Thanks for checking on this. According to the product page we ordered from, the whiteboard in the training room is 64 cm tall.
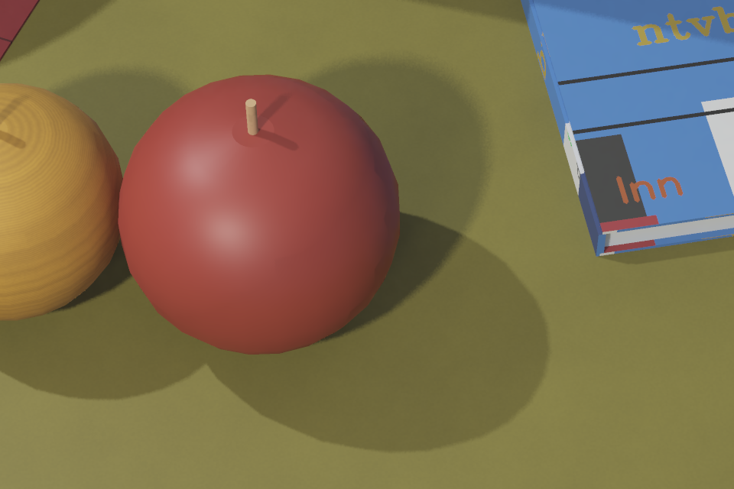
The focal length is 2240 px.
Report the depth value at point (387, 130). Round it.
Around 61 cm.
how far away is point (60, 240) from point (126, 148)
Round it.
Around 7 cm.
